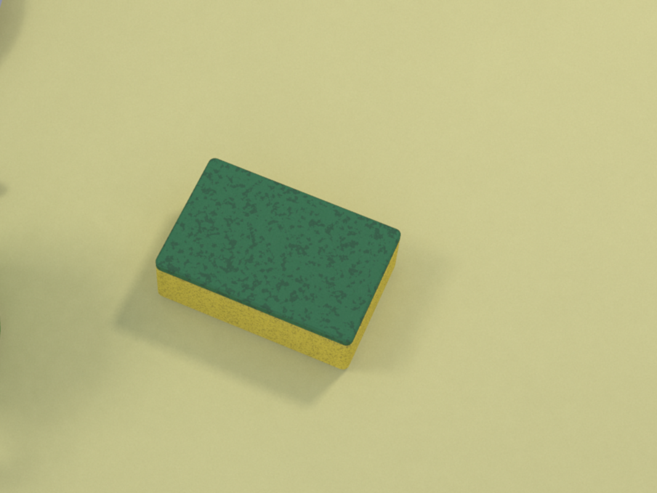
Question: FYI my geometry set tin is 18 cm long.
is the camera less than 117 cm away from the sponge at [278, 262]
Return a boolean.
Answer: true

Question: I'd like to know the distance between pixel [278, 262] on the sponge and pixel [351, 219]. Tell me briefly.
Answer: A string stretched from pixel [278, 262] on the sponge to pixel [351, 219] would measure 4 cm.

